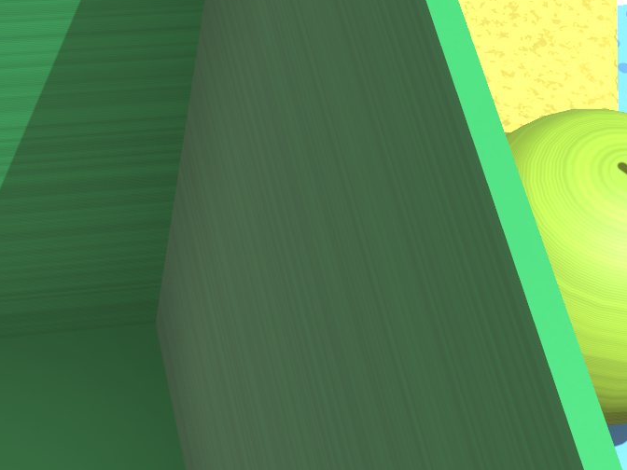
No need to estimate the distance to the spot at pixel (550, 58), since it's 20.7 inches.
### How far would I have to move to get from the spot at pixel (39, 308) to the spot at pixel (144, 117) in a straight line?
2.7 inches

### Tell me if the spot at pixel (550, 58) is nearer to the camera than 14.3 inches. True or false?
false

